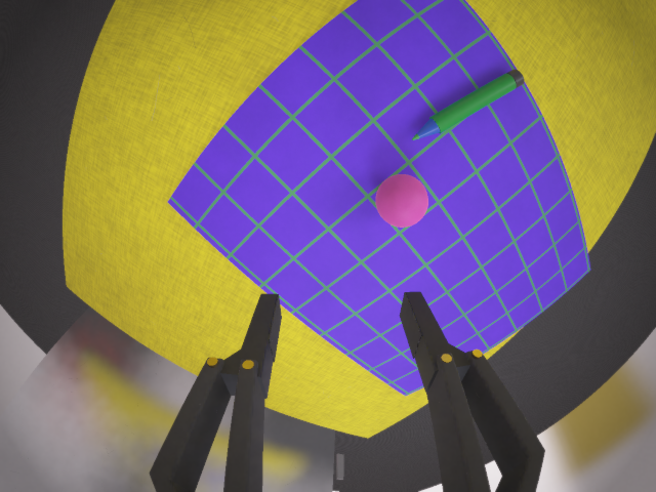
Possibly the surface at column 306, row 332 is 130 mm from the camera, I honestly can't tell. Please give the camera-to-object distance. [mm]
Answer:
291 mm.
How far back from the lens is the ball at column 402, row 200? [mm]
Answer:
177 mm.
